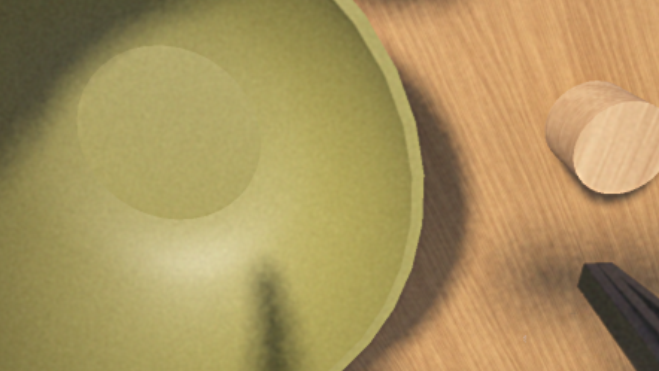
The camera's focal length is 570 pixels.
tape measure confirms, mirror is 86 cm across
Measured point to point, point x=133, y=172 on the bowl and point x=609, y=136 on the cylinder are 16 cm apart.
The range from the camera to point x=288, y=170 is 20 cm.
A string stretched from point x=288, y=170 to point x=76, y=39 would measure 8 cm.
